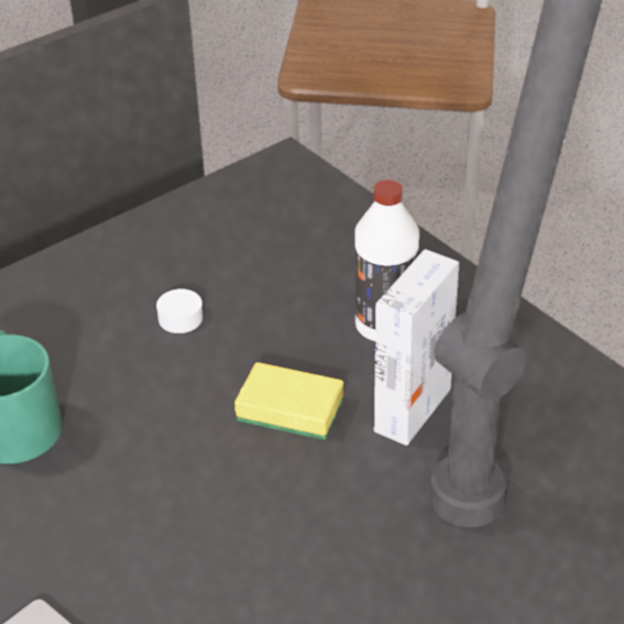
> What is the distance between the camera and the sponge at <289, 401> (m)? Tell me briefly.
Roughly 1.37 metres.
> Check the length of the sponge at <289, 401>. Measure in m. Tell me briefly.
close to 0.1 metres
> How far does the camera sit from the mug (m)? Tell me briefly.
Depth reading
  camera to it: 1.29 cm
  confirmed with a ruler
It looks closer to 1.29 metres, so I'd double-check that 1.29 cm.
